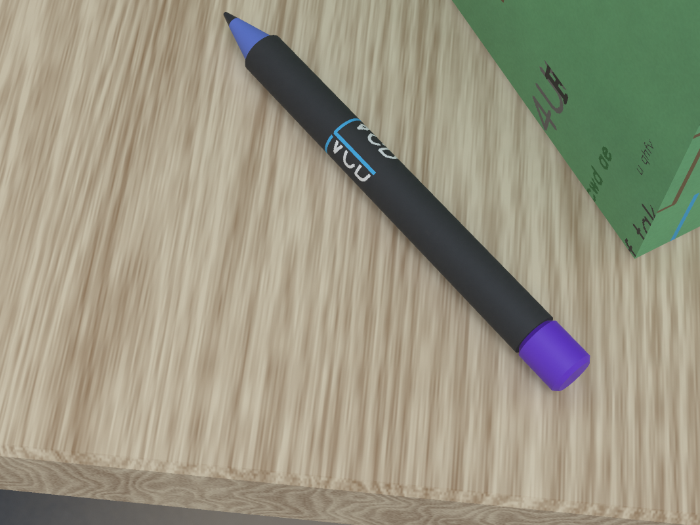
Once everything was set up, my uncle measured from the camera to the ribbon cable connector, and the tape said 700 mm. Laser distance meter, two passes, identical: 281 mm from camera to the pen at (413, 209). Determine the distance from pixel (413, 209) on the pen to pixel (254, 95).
It comes to 57 mm.
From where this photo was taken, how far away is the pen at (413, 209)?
The camera is 281 mm from the pen at (413, 209).
